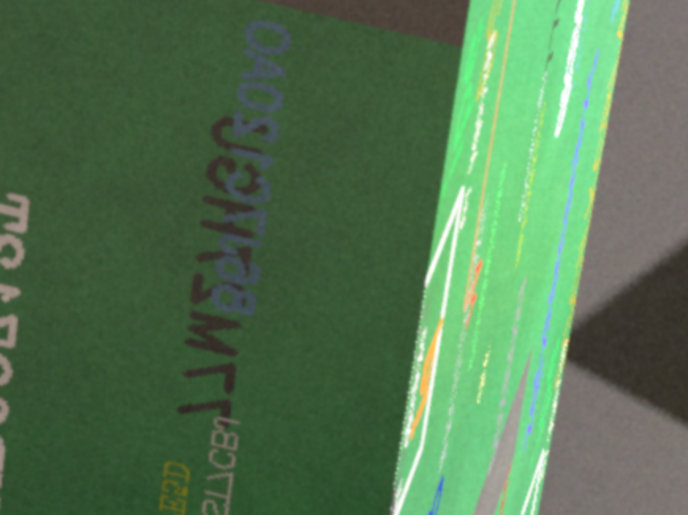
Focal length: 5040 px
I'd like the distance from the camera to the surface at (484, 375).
It's roughly 26.2 inches from the lens.

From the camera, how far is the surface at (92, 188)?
22.5 inches from the camera.

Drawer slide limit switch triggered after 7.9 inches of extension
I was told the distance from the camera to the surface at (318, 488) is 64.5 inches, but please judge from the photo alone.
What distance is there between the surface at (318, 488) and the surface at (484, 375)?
About 3.2 inches apart.

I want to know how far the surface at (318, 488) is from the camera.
Depth: 23.2 inches.

